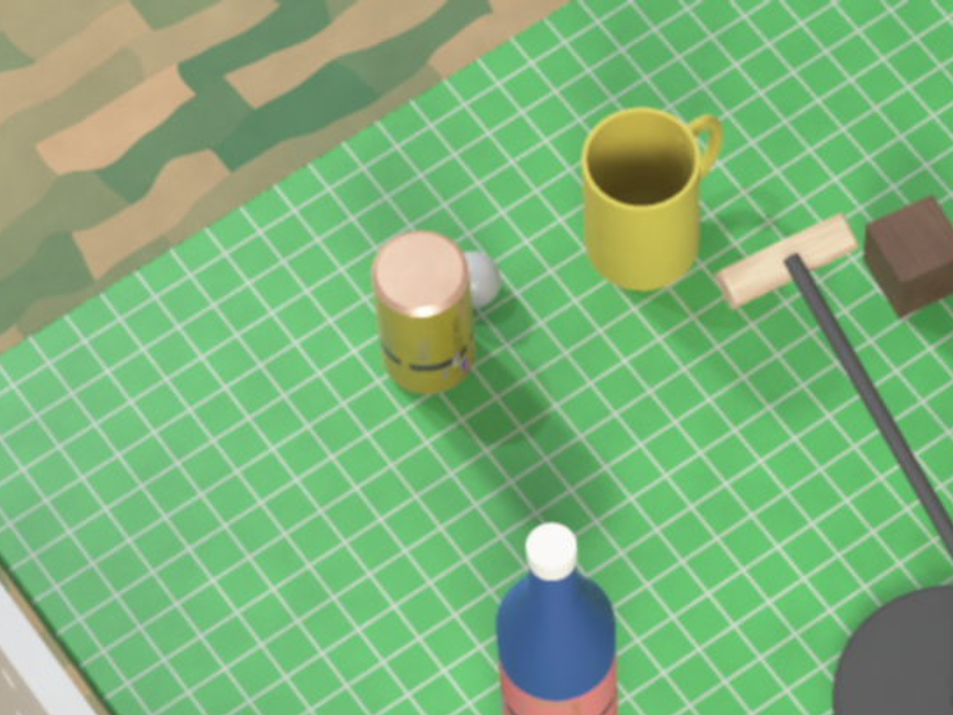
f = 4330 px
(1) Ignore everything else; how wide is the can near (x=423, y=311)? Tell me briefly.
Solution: Width-wise, the can near (x=423, y=311) comes in at 0.06 metres.
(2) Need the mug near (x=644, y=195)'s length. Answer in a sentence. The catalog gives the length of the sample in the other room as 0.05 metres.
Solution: The span of the mug near (x=644, y=195) along its longest direction is 0.13 metres.
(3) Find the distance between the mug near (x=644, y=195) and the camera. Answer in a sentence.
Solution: Measured from the camera, the mug near (x=644, y=195) is 3.08 metres away.
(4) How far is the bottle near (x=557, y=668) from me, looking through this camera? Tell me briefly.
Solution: The camera depth at the bottle near (x=557, y=668) is 2.71 metres.
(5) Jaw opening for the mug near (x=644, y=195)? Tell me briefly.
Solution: The mug near (x=644, y=195) has a width of 0.08 metres.
